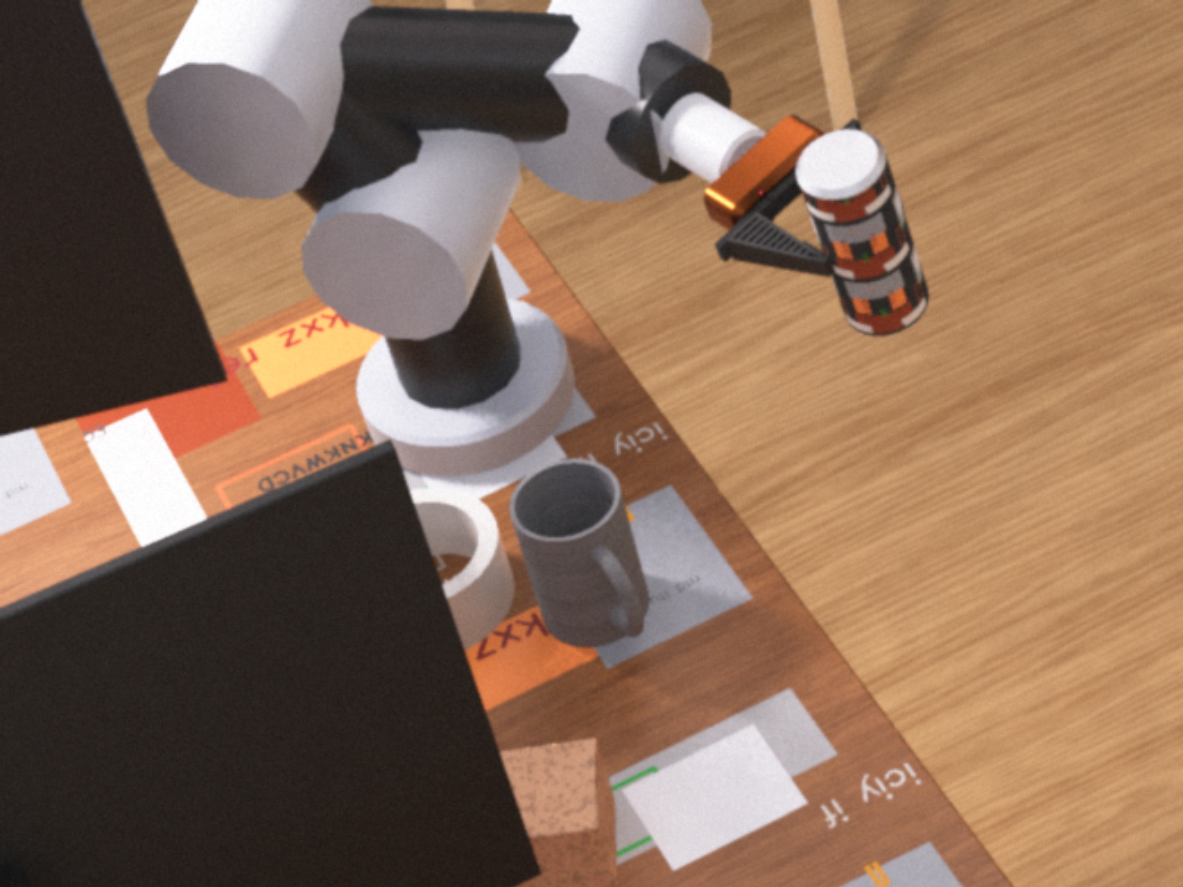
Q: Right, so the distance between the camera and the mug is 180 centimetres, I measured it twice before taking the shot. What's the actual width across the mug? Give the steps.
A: Depth = 180.0 cm (as stated)
Endpoints: (528, 567), (633, 539)
Size in pixels = sqrt((633 - 528)**2 + (567 - 539)**2) = 109 px
Focal length ~ 3140 px
Physical size = depth * size in pixels / focal length = 180.0 * 109 / 3140 = 6.2 cm
